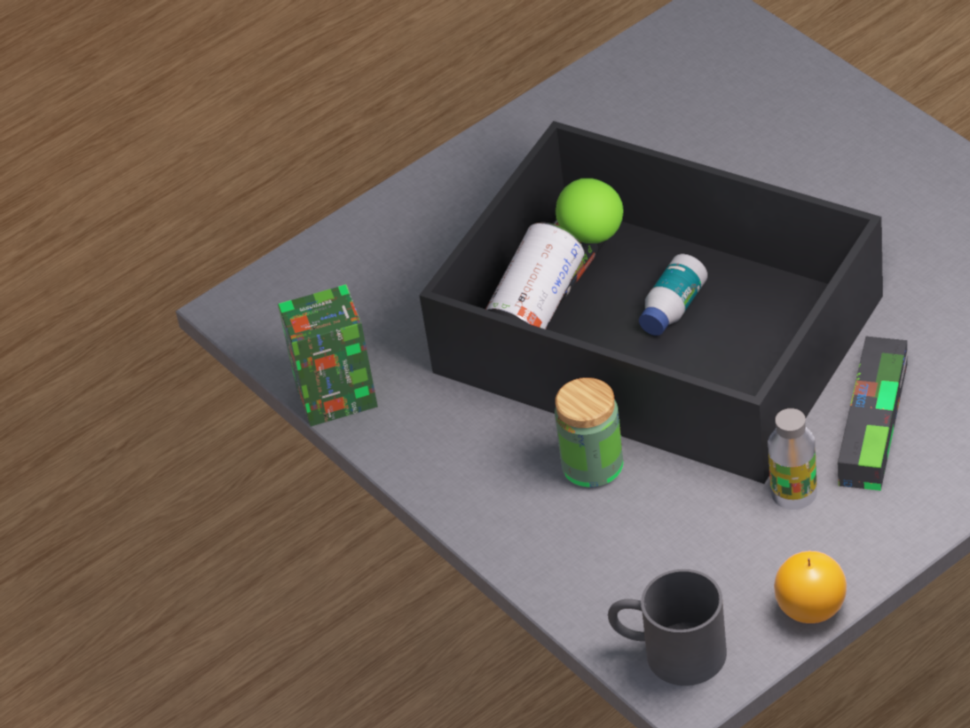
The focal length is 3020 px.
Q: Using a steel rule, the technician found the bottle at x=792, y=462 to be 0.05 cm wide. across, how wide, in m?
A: That 0.05 cm doesn't fit this picture. I'd estimate 0.05 metres.
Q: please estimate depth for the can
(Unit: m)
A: ~3.21 metres.
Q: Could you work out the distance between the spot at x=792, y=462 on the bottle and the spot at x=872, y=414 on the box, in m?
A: ~0.13 metres.
